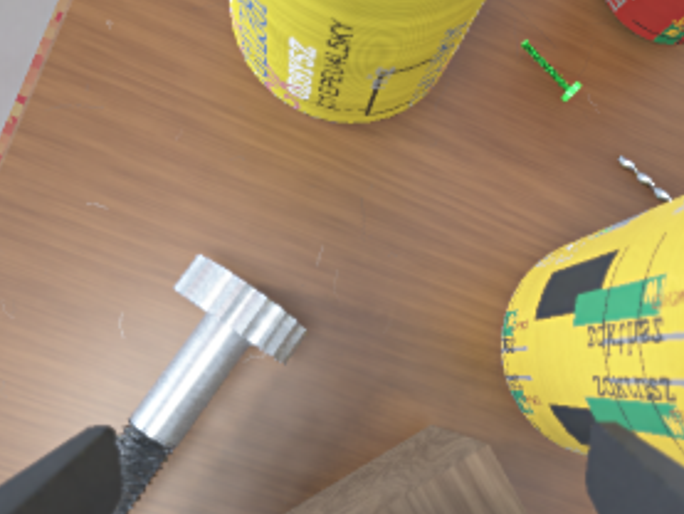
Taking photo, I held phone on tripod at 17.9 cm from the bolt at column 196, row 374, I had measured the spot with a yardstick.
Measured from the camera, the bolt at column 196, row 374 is 17.9 cm away.
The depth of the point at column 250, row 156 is 21.9 cm.
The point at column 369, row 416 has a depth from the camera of 20.8 cm.
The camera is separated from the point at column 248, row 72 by 22.3 cm.
